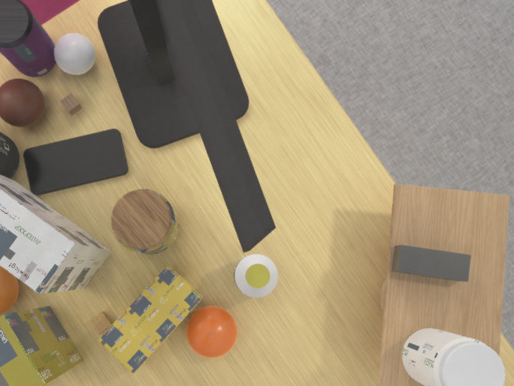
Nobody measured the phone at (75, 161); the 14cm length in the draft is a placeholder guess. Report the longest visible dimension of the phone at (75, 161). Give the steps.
Distance ≈ 85.2 cm
Opposite edges: (27, 173), (124, 150)
Size in the image = √((124 - 27)² + (173 - 150)²) = 100 px
Focal length ≈ 600 px
Real size = distance · size in the image / focal length = 85.2 · 100 / 600 = 14.2 cm
